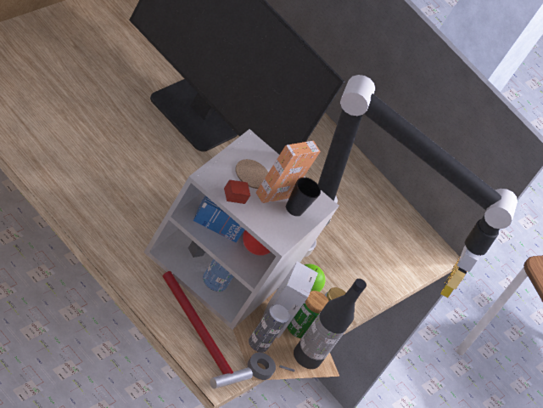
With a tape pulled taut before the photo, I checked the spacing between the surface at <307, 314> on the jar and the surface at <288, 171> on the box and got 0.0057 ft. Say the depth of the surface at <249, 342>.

Approximately 15.5 ft.

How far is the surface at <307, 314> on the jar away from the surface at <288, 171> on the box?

Roughly 1.3 ft. The 0.0057 ft figure must have the wrong number or unit.

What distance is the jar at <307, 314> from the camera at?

Approximately 15.5 ft.

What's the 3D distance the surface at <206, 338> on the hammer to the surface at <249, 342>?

Approximately 0.4 ft.

